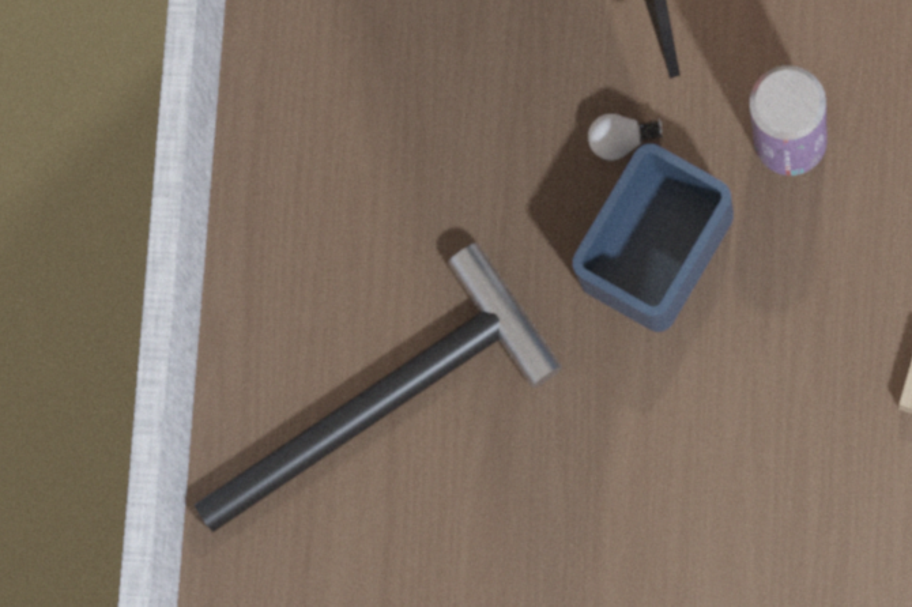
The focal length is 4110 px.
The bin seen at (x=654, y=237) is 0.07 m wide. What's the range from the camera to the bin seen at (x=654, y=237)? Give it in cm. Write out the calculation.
Actual size ≈ 7.0 cm (from the question)
Opposite edges: (603, 208), (706, 268)
Apparent size = √((706 − 603)² + (268 − 208)²) = 119 px
Distance from the camera = focal length × actual size ÷ apparent size = 4110 × 7.0 ÷ 119 = 241.8 cm
